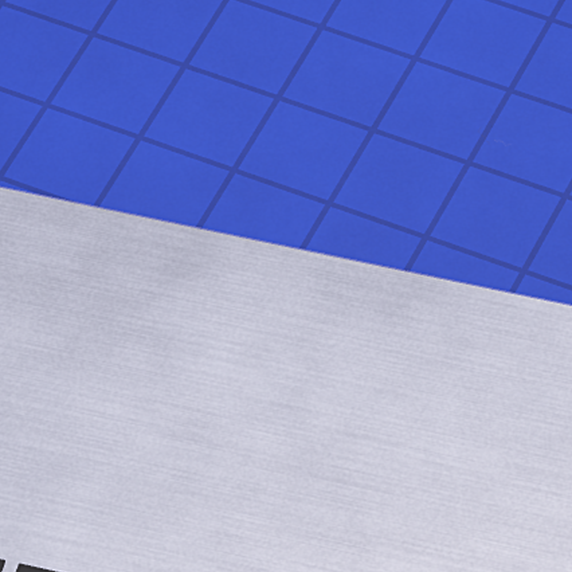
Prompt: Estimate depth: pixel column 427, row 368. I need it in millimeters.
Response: 1010 mm

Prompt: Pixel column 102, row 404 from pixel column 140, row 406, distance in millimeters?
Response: 8 mm

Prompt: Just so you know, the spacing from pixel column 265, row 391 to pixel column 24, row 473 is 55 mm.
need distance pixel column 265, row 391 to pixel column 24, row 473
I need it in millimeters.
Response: 55 mm

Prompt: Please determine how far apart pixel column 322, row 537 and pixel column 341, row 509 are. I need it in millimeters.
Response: 8 mm

